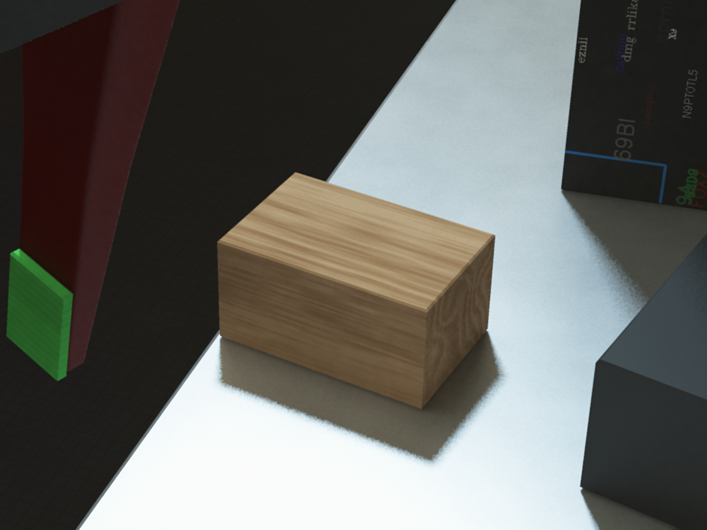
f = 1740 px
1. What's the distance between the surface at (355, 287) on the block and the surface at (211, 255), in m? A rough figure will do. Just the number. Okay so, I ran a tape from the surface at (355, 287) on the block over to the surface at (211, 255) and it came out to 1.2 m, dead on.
1.2
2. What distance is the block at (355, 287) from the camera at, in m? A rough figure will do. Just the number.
0.37
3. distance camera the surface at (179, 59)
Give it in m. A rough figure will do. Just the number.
1.86
